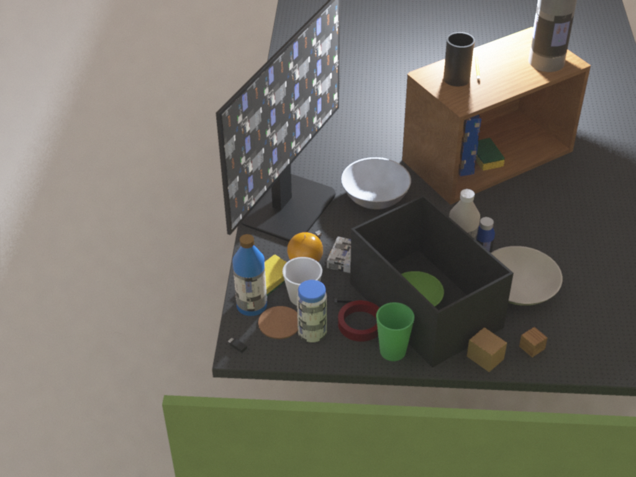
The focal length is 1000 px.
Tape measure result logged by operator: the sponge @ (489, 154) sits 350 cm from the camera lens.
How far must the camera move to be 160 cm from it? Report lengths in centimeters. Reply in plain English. That would be 190 cm.
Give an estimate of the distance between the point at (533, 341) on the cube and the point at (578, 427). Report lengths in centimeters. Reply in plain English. Taking depth into account, the point at (533, 341) on the cube and the point at (578, 427) are 68 cm apart.
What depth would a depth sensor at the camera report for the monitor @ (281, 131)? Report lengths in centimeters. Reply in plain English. The z-distance from the camera to the monitor @ (281, 131) is 312 cm.
